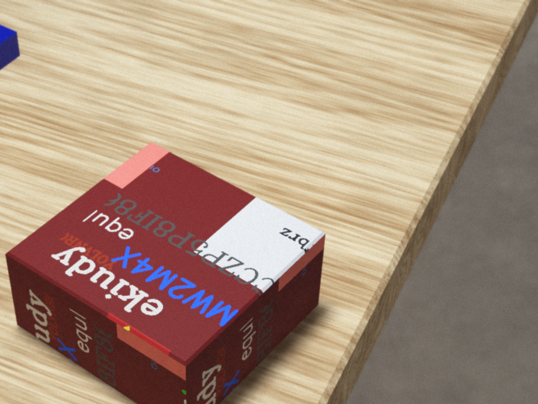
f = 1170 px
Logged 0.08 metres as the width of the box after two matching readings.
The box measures 0.08 metres across.
